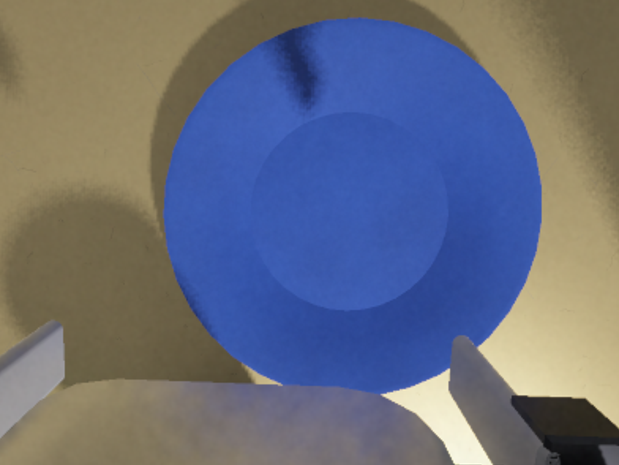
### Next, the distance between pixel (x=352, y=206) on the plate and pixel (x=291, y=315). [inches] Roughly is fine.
~2 inches

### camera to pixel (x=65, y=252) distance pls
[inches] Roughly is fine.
~10 inches

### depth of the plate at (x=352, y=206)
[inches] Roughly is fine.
~10 inches

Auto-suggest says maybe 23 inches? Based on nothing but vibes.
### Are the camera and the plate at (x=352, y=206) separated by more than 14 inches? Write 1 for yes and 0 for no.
0

